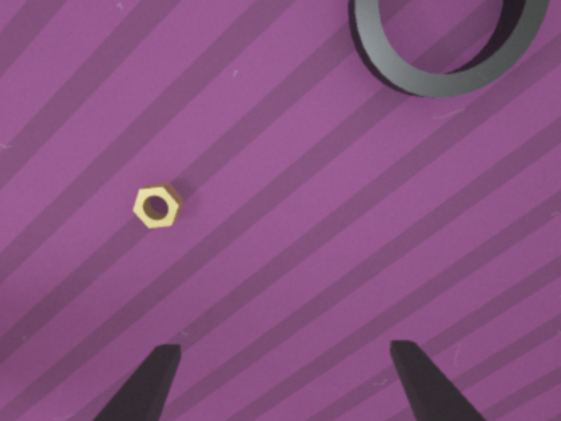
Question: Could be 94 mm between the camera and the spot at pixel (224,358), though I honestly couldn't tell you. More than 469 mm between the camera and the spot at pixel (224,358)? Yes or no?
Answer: No.

